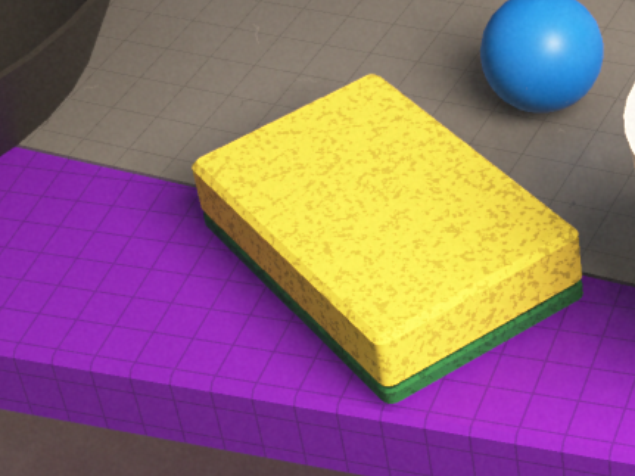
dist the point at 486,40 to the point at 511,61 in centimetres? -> They're about 1.4 centimeters apart.
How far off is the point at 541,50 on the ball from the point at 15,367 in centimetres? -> Approximately 19 centimeters.
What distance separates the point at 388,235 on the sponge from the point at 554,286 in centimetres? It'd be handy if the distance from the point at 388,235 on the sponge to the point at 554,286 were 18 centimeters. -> About 5 centimeters, straight-line.
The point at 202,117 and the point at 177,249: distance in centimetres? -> approx 6.7 centimeters
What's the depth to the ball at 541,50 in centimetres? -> 60.5 centimeters.
